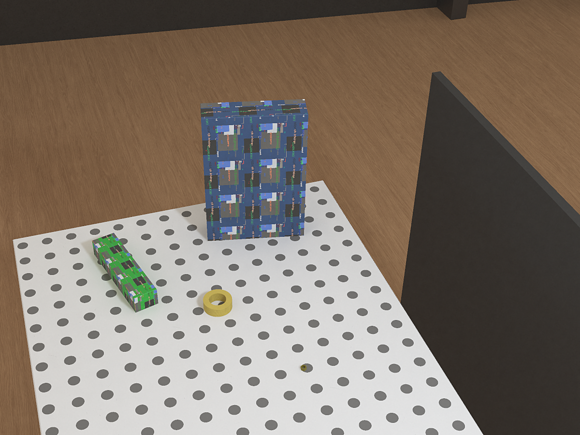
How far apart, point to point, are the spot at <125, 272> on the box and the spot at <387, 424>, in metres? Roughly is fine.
0.6 meters
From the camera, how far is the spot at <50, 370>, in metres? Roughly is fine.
1.5 meters
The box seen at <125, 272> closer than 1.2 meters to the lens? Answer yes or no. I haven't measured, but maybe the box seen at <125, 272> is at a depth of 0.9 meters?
No
